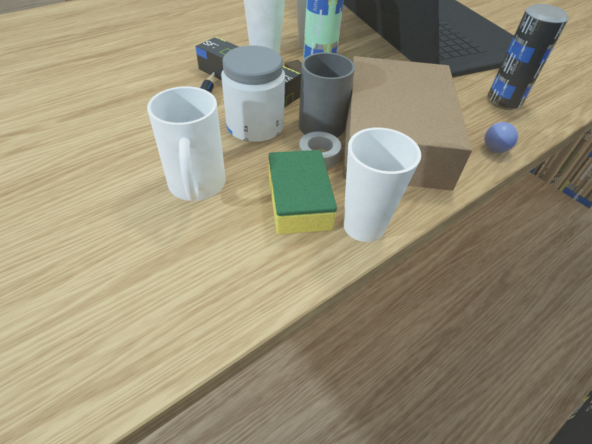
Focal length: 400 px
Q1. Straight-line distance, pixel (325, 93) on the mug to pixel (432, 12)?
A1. Approximately 0.22 meters.

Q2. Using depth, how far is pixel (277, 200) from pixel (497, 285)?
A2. 1.03 meters

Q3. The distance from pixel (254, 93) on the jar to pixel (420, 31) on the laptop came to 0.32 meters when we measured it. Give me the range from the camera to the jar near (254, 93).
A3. That's 0.48 meters.

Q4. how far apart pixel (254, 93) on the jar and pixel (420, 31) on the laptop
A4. No need to estimate: it's 0.32 meters.

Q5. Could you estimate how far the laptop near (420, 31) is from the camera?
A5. It's 0.63 meters away.

